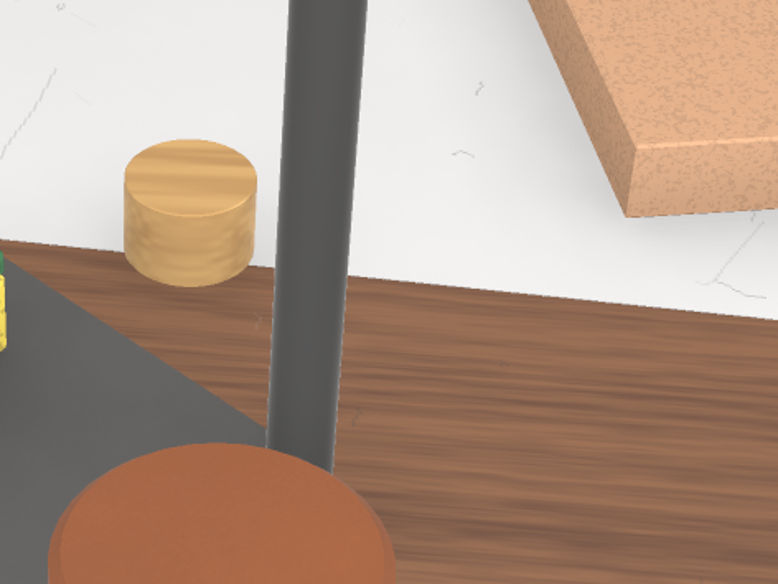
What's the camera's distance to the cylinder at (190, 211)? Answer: 61.5cm
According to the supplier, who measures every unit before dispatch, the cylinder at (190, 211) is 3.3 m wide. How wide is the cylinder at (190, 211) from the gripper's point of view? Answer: I think there's been a mix-up: it looks like 3.3cm, not 3.3 m.
